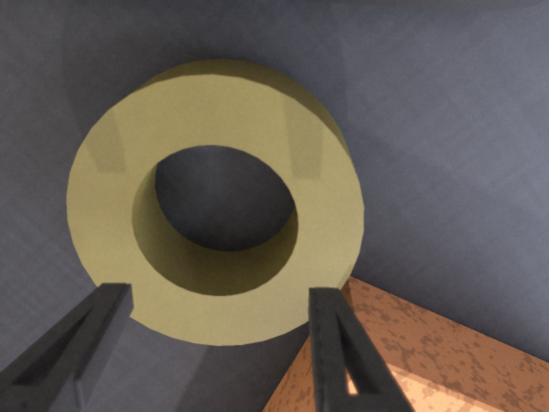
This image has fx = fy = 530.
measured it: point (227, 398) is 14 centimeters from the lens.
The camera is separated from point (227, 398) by 14 centimeters.
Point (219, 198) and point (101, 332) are 5 centimeters apart.
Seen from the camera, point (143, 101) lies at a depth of 9 centimeters.
